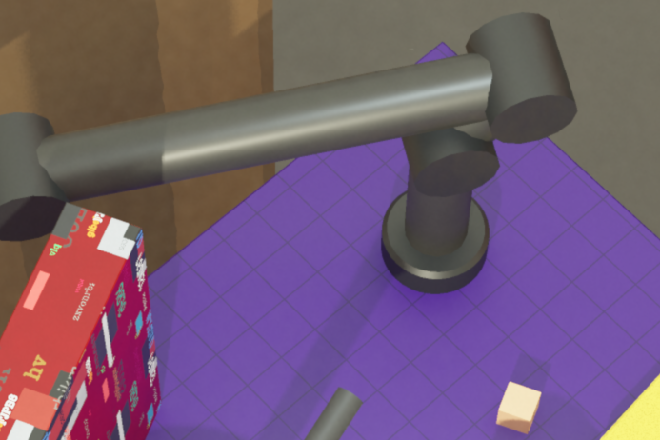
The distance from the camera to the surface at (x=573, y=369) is 2.1 meters.
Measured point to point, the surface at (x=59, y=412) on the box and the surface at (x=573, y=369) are 0.5 meters apart.
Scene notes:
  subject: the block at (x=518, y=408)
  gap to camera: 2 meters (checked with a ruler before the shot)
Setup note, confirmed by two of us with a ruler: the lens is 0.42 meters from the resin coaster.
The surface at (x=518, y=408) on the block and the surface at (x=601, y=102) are 1 meter apart.
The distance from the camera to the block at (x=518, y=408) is 2 meters.
